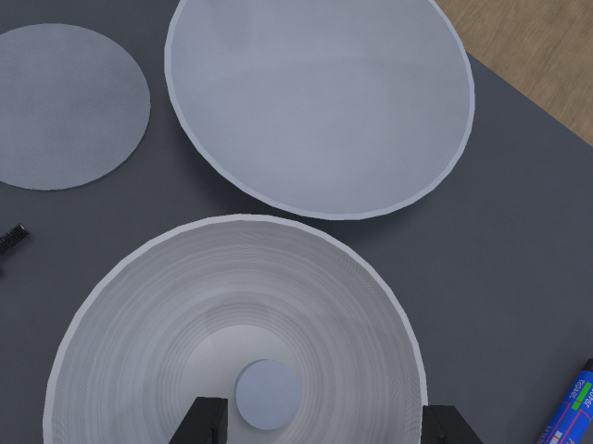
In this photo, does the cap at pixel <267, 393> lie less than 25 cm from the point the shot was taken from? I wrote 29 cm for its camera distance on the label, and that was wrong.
yes
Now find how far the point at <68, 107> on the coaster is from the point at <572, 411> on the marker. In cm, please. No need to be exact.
33
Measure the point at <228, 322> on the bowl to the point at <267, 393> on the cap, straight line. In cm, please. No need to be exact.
4
